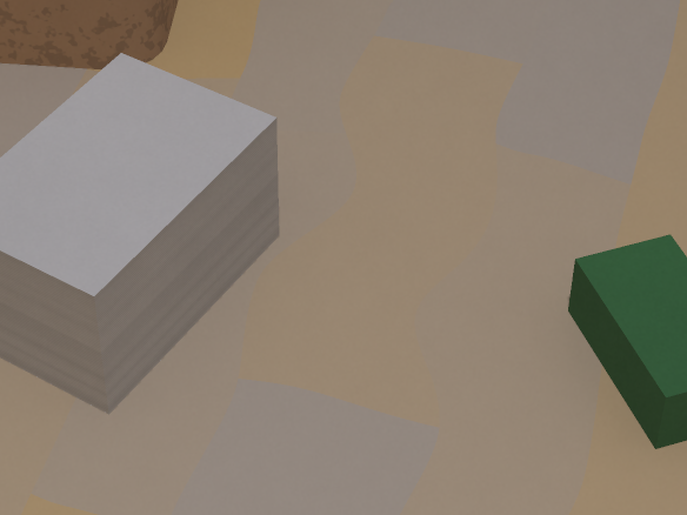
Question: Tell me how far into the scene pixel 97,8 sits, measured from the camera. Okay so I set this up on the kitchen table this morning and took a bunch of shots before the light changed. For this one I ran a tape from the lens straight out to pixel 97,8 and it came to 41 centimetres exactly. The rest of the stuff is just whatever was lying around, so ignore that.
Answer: 41 centimetres.

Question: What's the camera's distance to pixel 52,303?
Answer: 33.4 centimetres.

